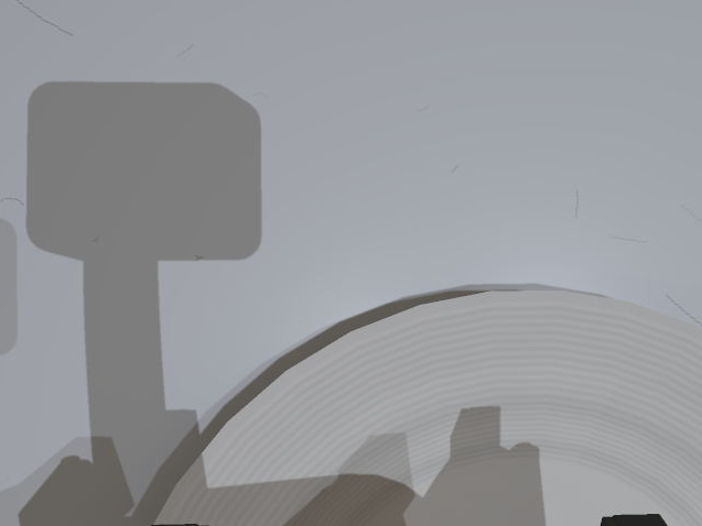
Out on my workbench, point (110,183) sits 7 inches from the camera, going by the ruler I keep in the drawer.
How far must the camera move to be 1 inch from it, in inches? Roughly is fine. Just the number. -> 6
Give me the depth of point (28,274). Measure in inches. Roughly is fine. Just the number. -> 7
